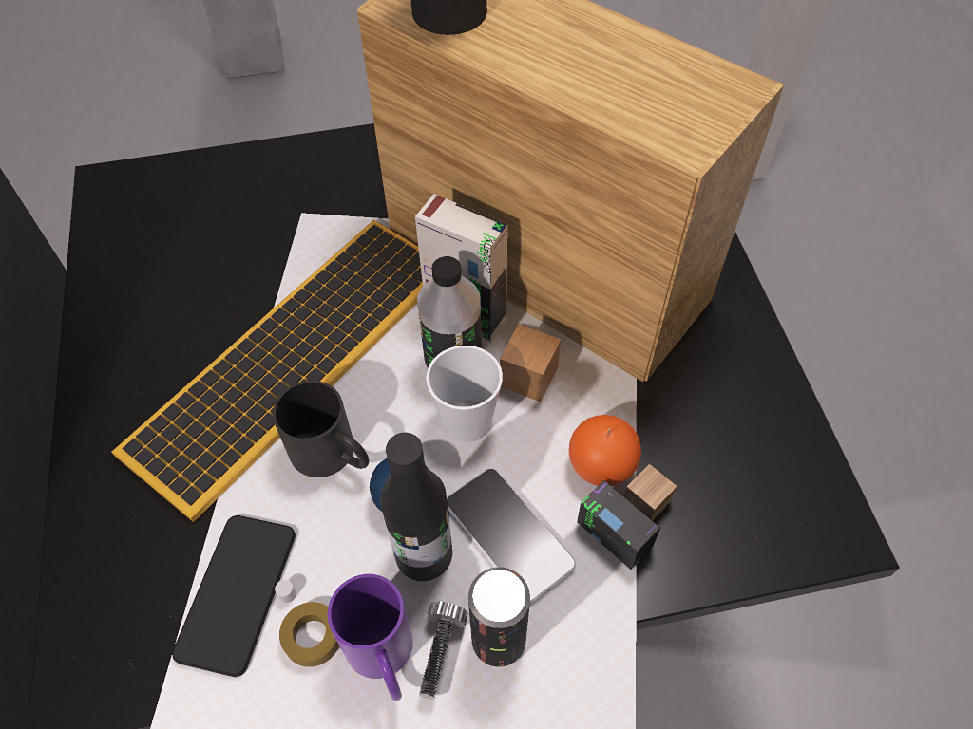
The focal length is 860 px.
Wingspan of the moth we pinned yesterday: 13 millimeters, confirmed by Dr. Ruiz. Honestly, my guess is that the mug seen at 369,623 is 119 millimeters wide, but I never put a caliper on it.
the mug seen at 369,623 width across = 62 millimeters.
